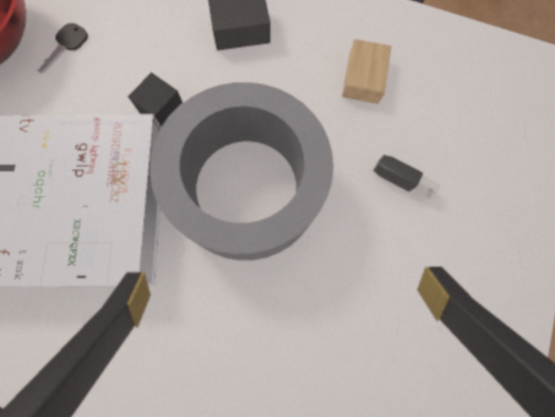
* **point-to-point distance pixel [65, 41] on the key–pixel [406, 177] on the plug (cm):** 30
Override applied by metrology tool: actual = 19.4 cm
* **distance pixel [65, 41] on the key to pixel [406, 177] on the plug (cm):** 19.4
